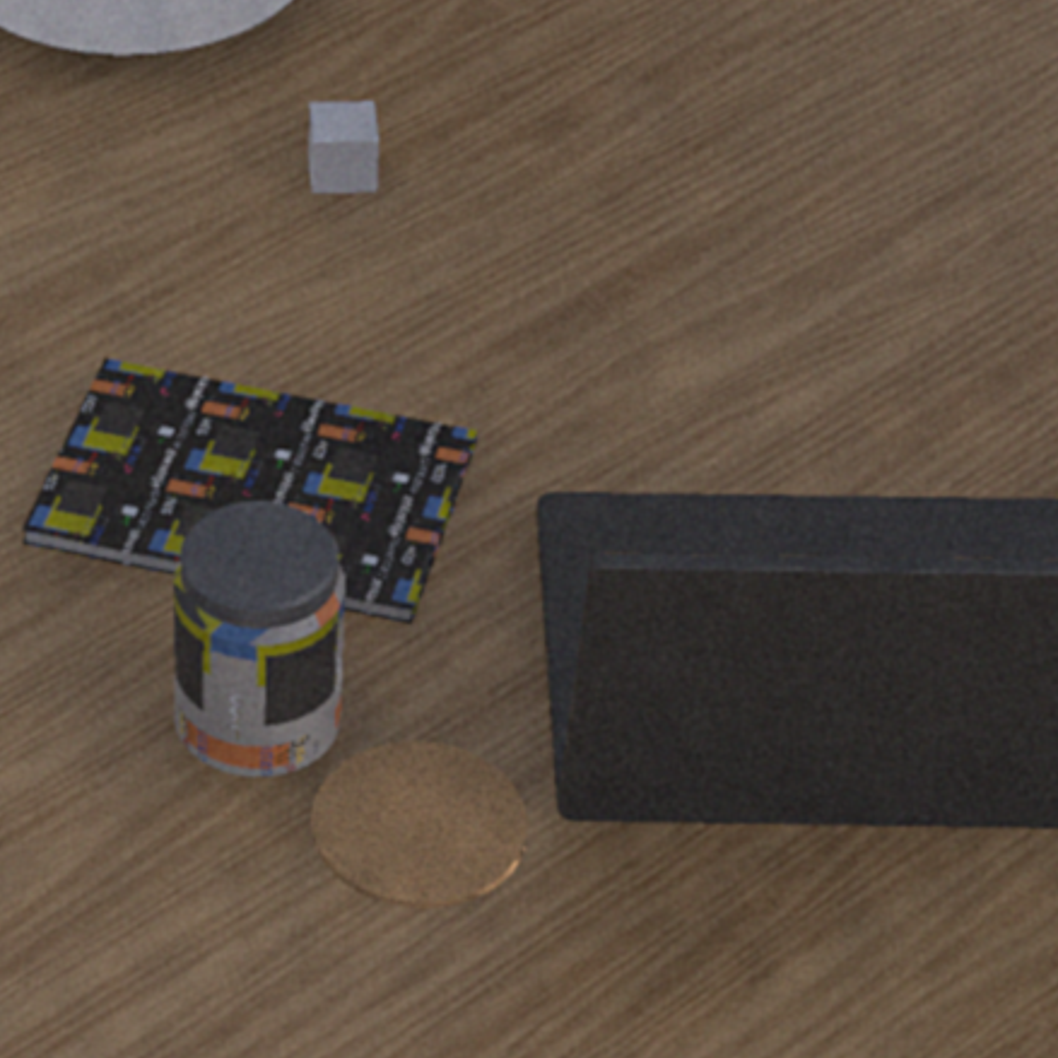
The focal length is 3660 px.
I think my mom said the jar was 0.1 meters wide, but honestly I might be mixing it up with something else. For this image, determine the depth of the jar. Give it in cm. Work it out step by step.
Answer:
Real span: about 7.5 cm
Endpoints: (174, 638), (341, 638)
Apparent span = 341 - 174 = 167 px
Depth = focal length * real span / apparent span = 3660 * 7.5 / 167 = 164.4 cm
